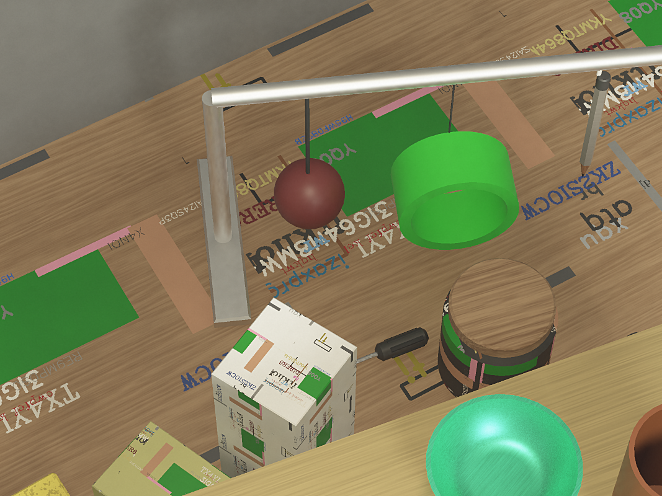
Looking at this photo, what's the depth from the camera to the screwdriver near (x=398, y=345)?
Depth: 57 inches.
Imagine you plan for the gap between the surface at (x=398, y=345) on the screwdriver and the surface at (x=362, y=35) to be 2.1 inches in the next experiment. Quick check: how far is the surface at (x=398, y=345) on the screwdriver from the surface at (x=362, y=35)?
12.8 inches
